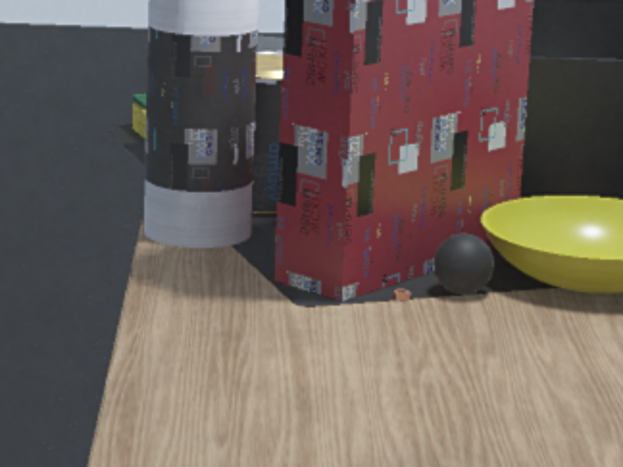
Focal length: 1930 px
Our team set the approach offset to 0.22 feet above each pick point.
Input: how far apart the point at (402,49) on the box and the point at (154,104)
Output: 0.6 feet.
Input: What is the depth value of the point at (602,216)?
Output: 4.5 feet.
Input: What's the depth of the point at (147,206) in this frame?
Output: 4.5 feet.
